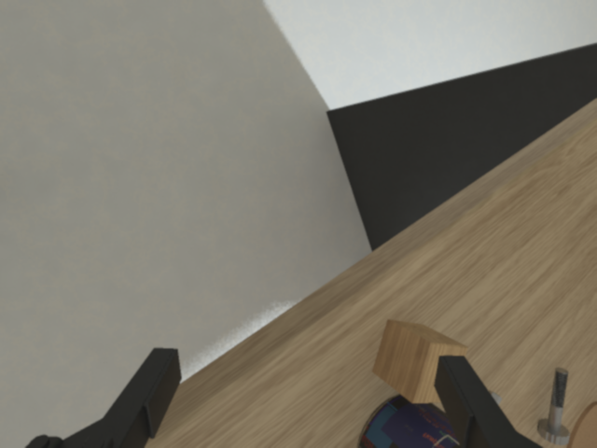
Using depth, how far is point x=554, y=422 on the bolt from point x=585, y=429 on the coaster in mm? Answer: 113 mm
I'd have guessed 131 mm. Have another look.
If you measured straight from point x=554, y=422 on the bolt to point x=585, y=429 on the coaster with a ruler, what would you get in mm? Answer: Approximately 113 mm.
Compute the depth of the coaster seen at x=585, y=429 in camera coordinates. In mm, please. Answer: Roughly 381 mm.
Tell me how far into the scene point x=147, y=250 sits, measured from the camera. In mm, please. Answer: Looks like 1011 mm.
